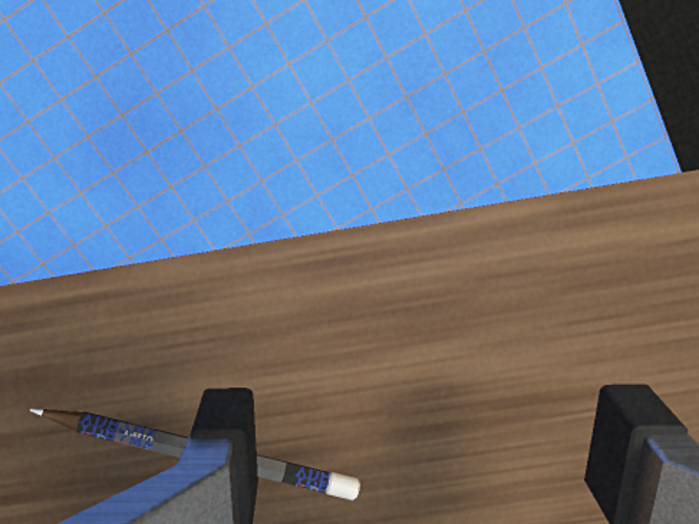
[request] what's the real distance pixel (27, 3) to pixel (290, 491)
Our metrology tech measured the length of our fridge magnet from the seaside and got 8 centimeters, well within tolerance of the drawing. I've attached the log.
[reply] 18.2 centimeters.
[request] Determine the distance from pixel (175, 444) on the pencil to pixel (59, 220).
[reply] 8.5 centimeters.
